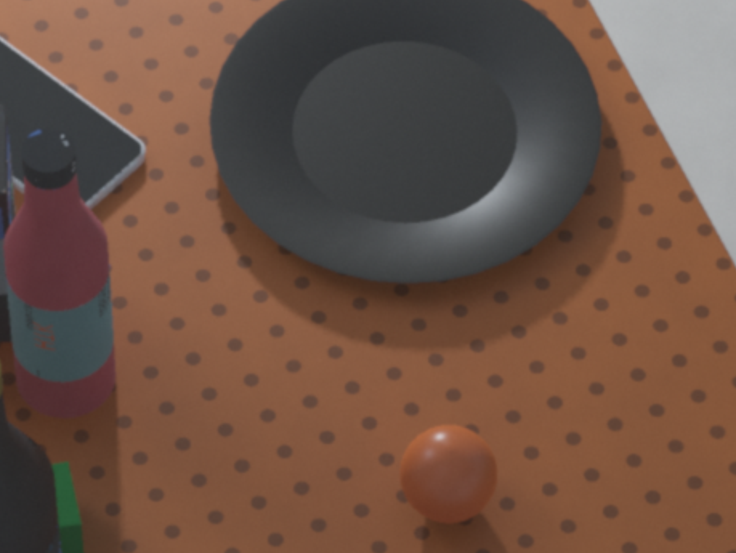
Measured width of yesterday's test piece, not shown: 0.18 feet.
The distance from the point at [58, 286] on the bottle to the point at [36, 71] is 1 foot.
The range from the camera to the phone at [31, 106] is 9 feet.
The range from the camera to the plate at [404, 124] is 9 feet.
